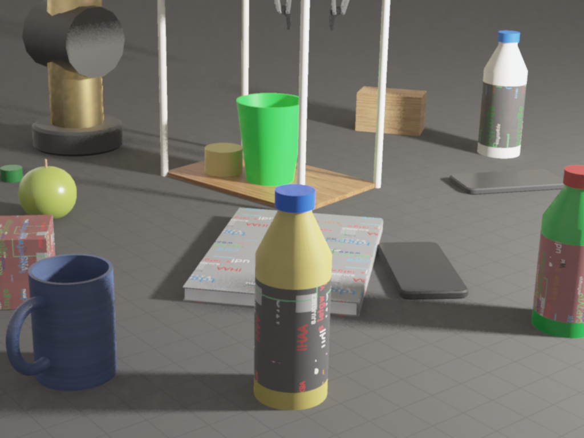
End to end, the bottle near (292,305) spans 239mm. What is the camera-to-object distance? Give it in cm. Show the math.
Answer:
Actual size = 23.9 cm (your figure)
Opposite edges: (291, 410), (294, 183)
Size in pixels = √((294 − 291)² + (410 − 183)²) = 227 px
Focal length ≈ 1030 px
Depth = focal length × actual size / size in pixels = 1030 × 23.9 / 227 = 108.4 cm
